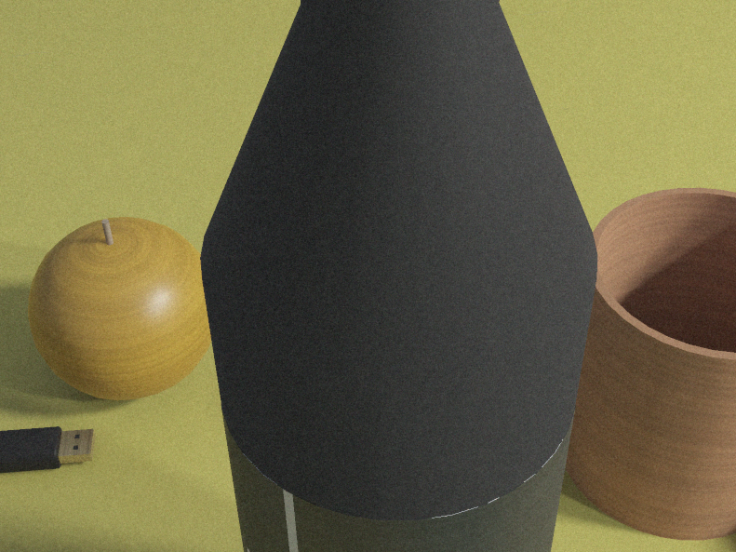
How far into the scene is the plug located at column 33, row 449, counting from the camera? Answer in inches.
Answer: 15.8
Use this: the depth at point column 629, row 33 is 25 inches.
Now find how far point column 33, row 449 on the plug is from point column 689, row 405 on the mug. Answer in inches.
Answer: 9
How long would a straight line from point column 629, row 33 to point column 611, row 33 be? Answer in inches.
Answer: 0.4
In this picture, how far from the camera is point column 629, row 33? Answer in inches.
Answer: 25
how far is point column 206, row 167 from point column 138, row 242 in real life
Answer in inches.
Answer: 5.8
